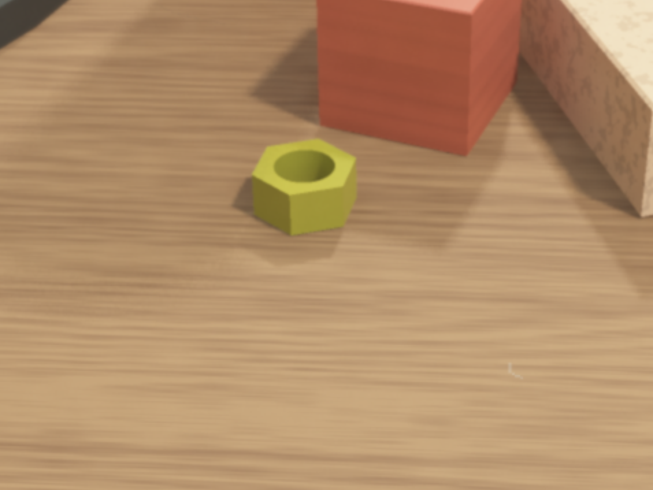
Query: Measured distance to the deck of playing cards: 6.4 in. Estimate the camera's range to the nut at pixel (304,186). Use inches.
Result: ~13 in
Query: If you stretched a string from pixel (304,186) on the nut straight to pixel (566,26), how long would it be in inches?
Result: ~2.9 in
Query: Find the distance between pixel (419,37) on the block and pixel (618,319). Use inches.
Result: ~3 in
